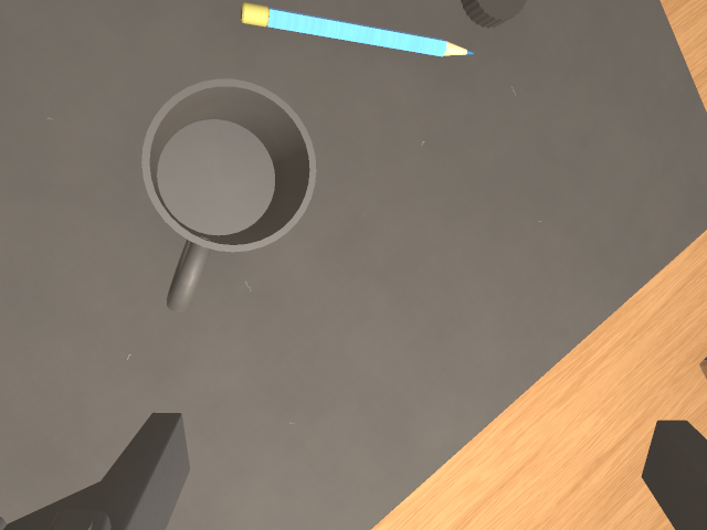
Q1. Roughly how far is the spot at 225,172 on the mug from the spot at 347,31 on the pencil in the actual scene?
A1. Roughly 4.4 inches in a straight line.

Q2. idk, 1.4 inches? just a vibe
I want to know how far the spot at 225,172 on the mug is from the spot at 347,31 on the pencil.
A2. The distance is about 4.4 inches.

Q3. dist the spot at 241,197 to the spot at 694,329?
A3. ~66.5 inches

